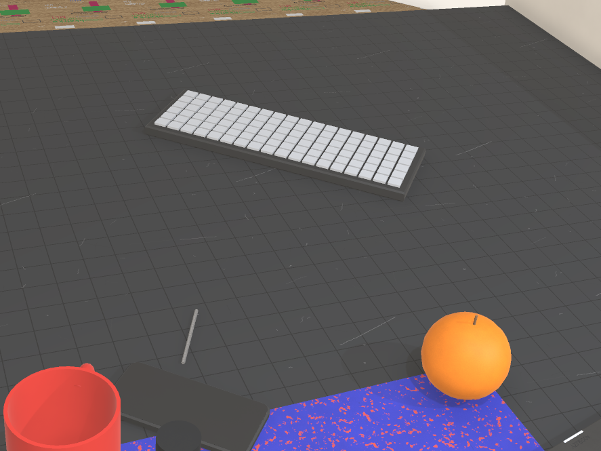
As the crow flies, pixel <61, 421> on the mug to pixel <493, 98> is 940 mm.
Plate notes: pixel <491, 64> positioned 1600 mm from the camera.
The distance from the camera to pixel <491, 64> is 1600 mm.
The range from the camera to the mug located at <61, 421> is 770 mm.
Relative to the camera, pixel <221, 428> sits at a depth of 838 mm.
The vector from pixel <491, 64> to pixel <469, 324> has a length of 817 mm.
